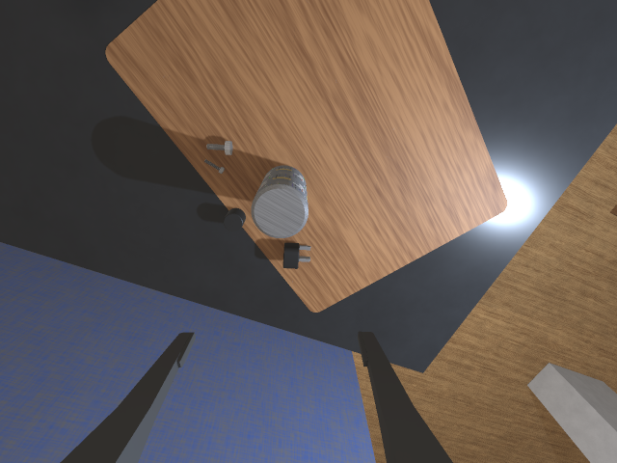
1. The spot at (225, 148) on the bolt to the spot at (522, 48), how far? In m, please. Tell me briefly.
About 0.414 meters, straight-line.
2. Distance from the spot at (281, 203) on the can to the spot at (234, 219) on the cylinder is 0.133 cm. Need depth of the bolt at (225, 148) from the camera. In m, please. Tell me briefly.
Roughly 0.402 meters.
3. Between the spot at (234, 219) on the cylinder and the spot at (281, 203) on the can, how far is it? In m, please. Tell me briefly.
About 0.133 meters, going by the photo. Is 0.133 cm a typo?
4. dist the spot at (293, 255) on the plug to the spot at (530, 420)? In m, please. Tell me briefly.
roughly 2.627 meters
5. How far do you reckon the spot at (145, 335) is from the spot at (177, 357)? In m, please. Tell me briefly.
approx 0.704 meters
